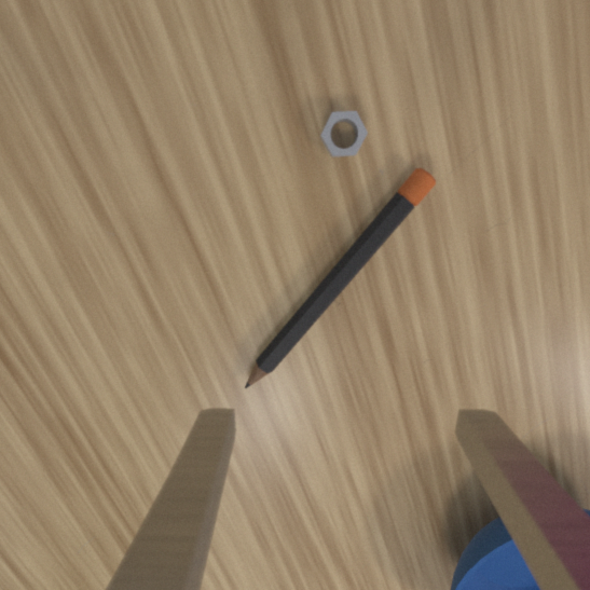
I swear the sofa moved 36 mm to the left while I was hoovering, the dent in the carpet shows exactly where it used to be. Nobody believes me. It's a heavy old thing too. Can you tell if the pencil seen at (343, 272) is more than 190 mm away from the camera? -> No.
